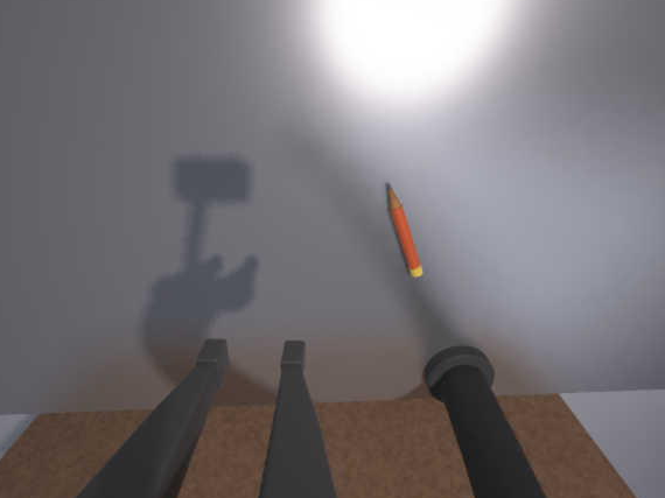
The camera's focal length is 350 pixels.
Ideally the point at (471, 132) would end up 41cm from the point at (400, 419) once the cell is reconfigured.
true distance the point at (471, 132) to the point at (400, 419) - 63.1cm
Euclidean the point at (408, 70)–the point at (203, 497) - 74.3cm
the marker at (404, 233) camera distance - 38.5cm
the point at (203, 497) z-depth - 62.8cm
